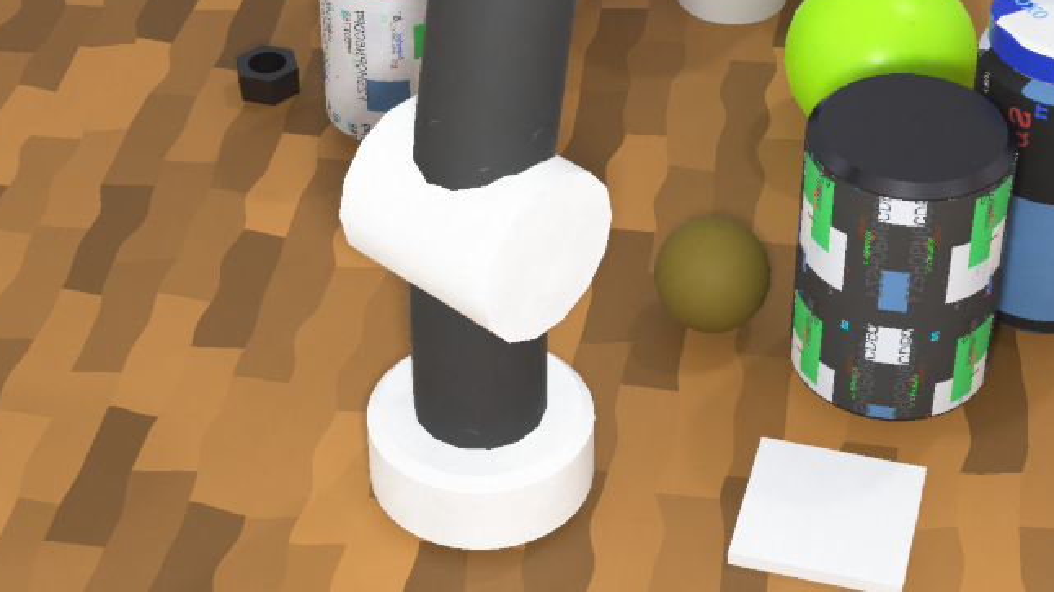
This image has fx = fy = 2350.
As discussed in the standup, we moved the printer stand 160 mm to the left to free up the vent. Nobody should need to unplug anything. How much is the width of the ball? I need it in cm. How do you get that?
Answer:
Distance from the camera ~ 88.7 cm
Opposite edges: (655, 274), (769, 274)
Span in the image = 769 - 655 = 114 px
Actual span = distance from the camera * span in the image / focal length = 88.7 * 114 / 2350 = 4.3 cm
